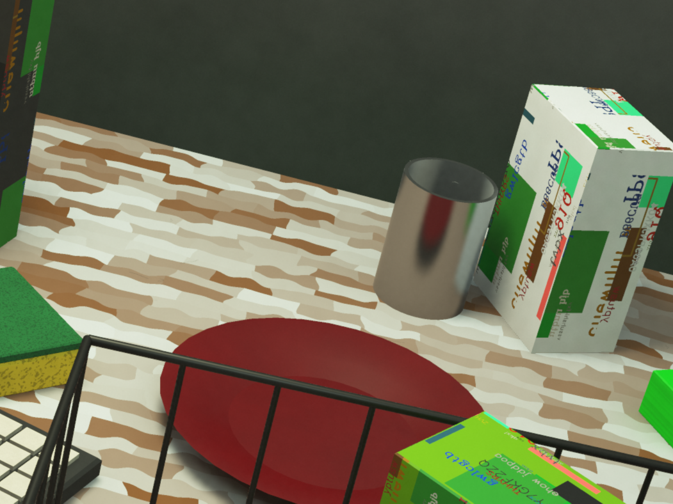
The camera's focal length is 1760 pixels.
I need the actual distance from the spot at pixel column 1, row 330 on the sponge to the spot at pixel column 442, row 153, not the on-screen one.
around 60.1 cm

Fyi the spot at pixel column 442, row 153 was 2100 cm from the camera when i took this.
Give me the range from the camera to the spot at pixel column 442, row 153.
Roughly 153.8 cm. The 2100 cm figure must have the wrong number or unit.

